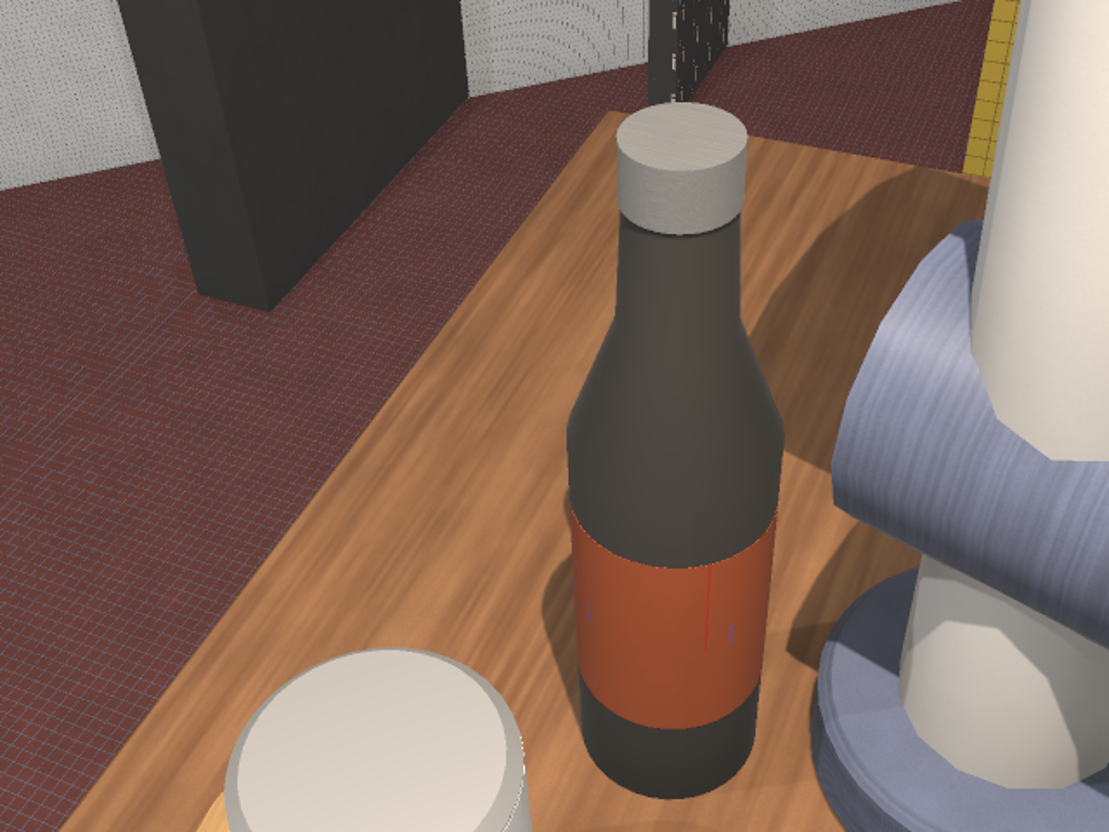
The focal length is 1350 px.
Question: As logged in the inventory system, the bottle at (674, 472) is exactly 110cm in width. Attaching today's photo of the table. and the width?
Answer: It looks closer to 5.7cm, so I'd double-check that 110cm.

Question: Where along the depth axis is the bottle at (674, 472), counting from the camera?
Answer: 34.7cm

